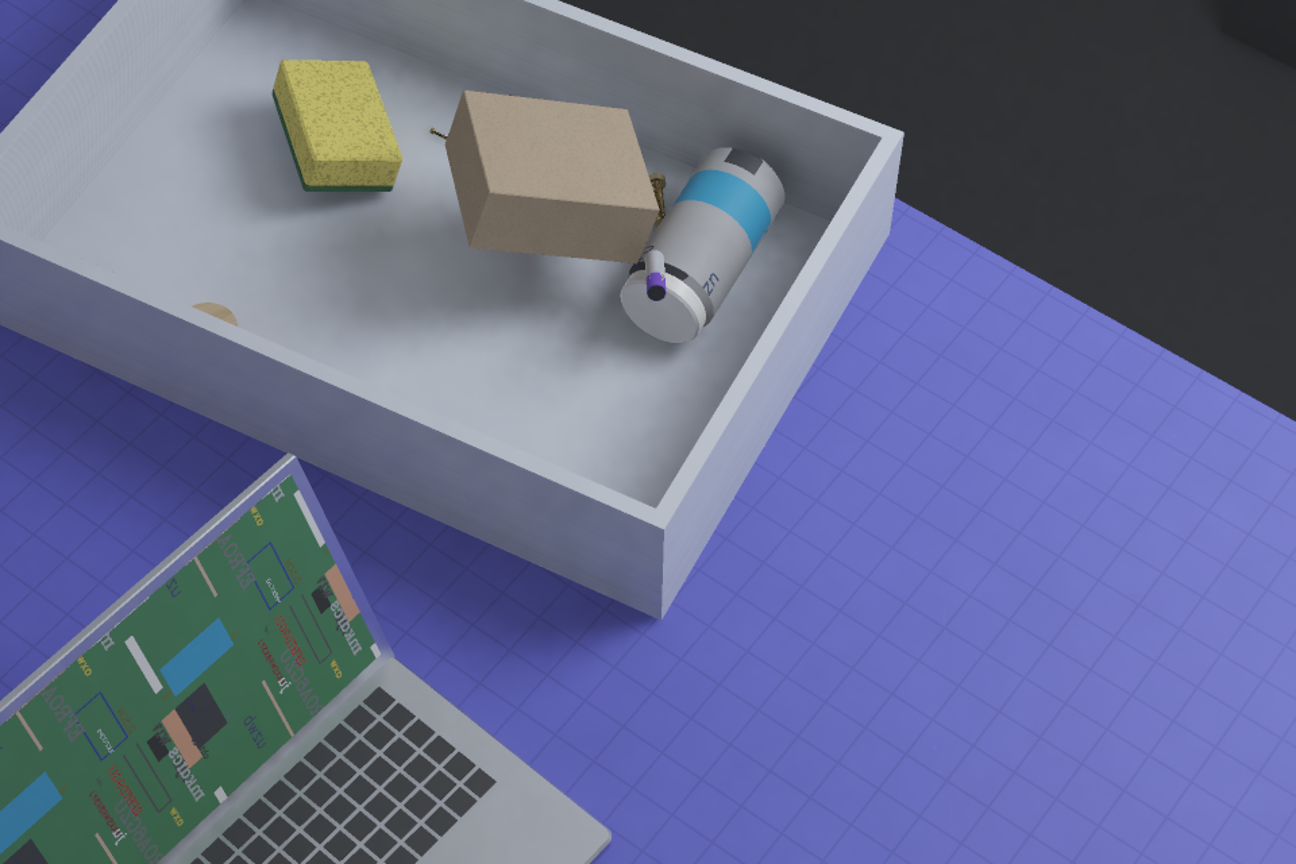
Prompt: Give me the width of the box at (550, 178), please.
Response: approximately 0.15m

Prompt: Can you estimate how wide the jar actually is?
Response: approximately 0.07m

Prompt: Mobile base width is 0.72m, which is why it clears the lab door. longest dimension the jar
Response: approximately 0.16m

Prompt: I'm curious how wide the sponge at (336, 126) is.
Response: approximately 0.08m

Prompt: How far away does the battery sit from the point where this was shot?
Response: approximately 1.82m

